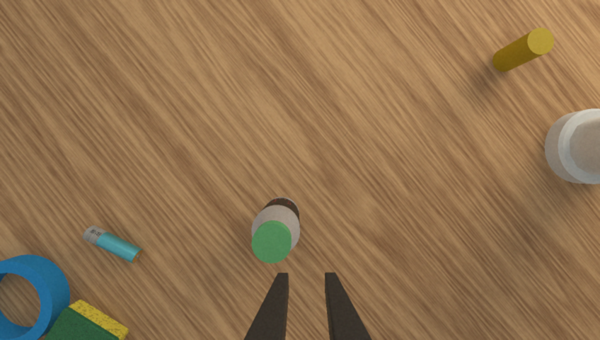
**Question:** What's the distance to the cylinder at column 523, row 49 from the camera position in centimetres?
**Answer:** 28.7 centimetres

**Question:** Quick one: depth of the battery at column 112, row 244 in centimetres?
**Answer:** 31 centimetres

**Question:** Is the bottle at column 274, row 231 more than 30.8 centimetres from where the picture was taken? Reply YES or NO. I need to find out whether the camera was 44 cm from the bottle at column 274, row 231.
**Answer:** NO

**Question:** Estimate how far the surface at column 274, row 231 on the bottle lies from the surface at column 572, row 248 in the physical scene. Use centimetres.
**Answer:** 39 centimetres

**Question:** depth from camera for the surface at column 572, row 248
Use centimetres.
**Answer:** 33.3 centimetres

